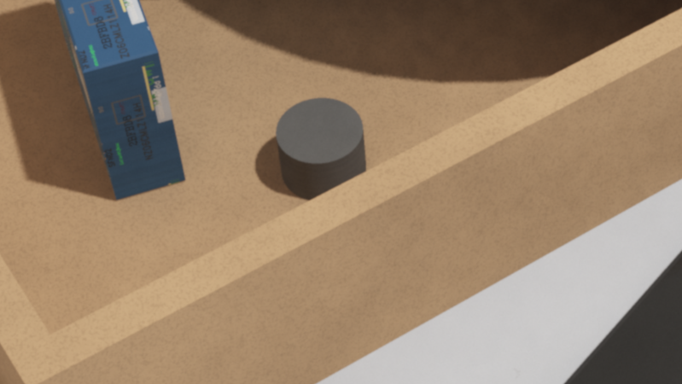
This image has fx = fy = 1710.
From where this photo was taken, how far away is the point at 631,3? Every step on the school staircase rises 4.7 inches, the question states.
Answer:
26.3 inches.
